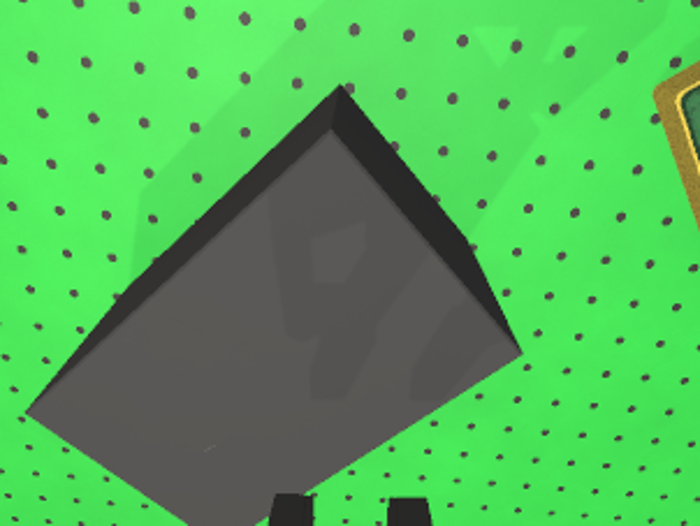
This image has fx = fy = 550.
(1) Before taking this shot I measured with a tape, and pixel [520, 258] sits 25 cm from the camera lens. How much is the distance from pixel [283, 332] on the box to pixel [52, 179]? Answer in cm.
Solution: About 14 cm.
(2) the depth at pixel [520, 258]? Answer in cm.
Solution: 25 cm.
